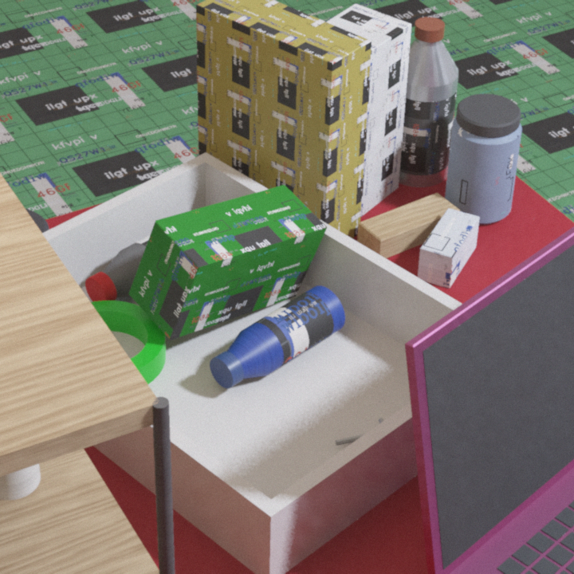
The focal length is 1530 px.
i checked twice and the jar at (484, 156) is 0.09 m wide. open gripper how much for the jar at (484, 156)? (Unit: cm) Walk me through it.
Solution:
True span = 9.0 cm (your figure)
There's nothing to calculate: the width is 9.0 cm.
